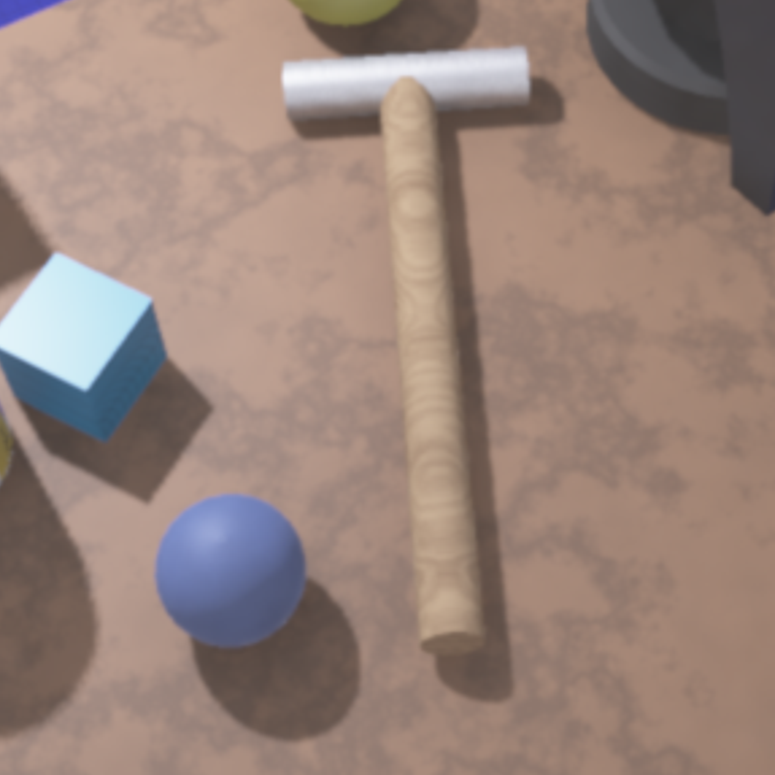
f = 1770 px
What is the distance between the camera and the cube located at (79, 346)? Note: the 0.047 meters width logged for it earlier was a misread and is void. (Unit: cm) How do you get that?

Actual size ≈ 6.2 cm
Edge pixels: (19, 302), (142, 390)
Size in pixels = √((142 − 19)² + (390 − 302)²) = 151 px
Depth = focal length × actual size / size in pixels = 1770 × 6.2 / 151 = 72.7 cm
